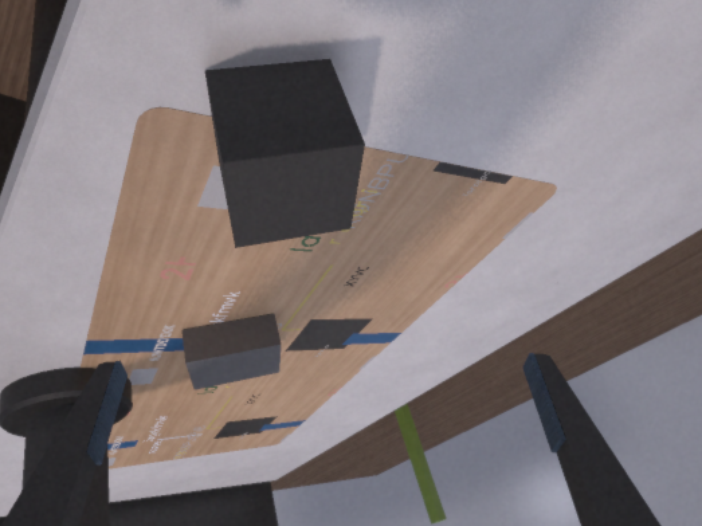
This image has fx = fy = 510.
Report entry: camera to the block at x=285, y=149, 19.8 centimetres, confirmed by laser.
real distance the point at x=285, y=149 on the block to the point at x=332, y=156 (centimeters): 1.9
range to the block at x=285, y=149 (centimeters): 19.8
